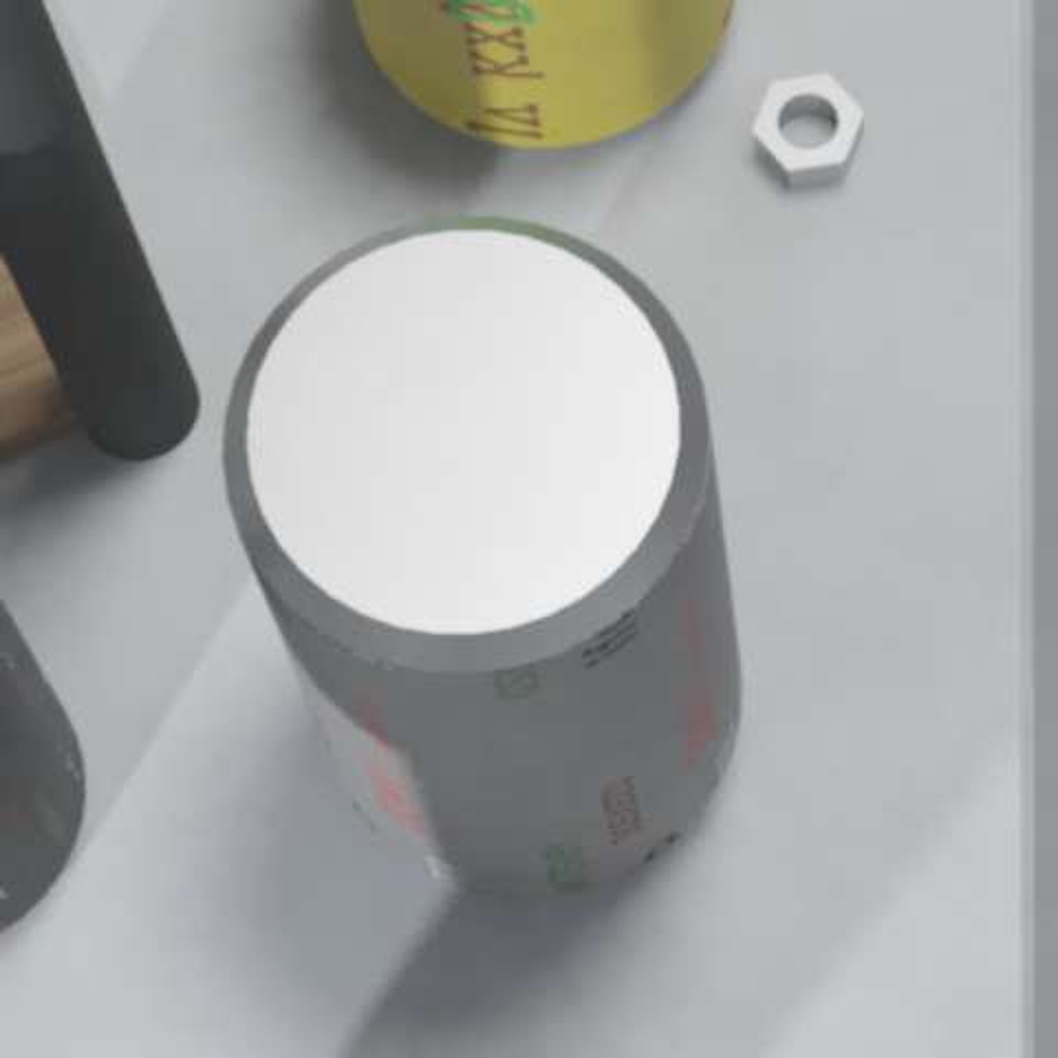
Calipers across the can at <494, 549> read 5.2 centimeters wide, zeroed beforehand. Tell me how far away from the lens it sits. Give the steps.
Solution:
True span ≈ 5.2 cm (given)
Opposite edges: (262, 590), (721, 525)
Span in the image = √((721 - 262)² + (590 - 525)²) = 464 px
Focal length ≈ 4750 px
Distance from the camera = focal length × true span / span in the image = 4750 × 5.2 / 464 = 53.2 cm
